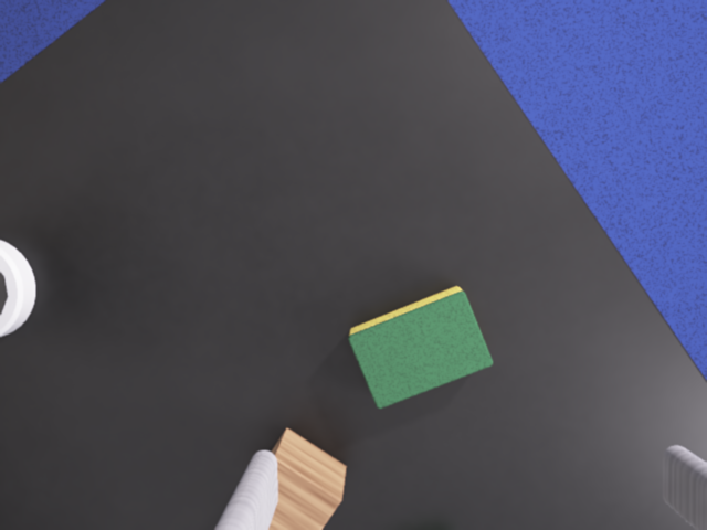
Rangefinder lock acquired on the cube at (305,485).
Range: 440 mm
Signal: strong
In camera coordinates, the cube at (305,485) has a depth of 440 mm.
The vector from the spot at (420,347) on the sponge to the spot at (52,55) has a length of 398 mm.
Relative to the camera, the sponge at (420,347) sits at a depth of 457 mm.
